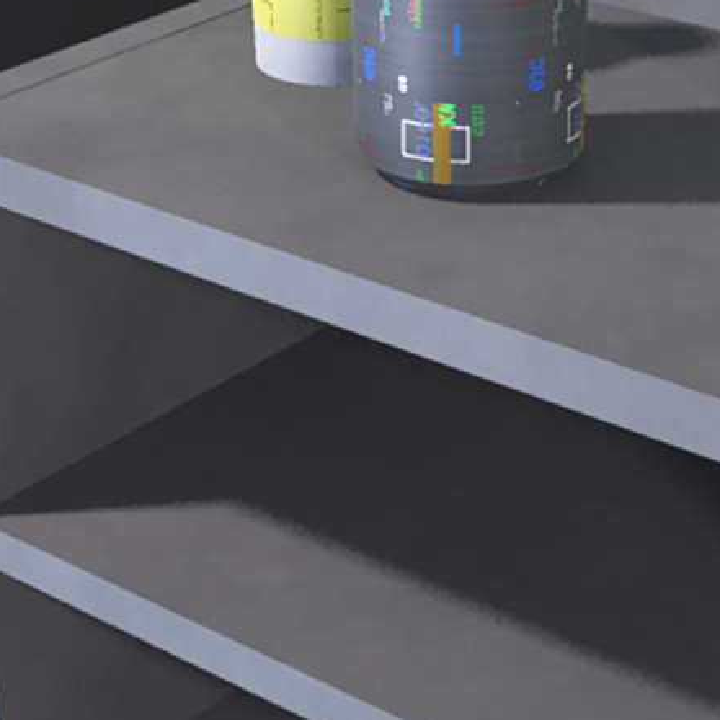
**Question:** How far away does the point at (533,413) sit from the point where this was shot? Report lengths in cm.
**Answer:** 81

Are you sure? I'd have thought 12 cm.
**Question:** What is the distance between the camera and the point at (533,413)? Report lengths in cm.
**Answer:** 81

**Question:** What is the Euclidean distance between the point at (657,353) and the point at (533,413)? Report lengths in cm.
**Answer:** 26.8

